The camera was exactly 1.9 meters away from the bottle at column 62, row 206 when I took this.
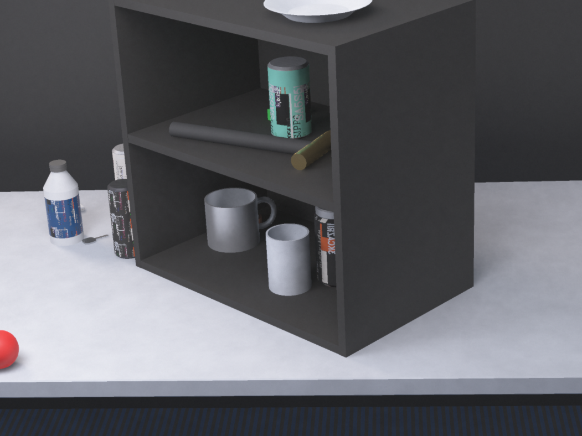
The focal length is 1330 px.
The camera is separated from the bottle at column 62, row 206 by 1.9 meters.
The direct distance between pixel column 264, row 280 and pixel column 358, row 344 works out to 0.21 meters.
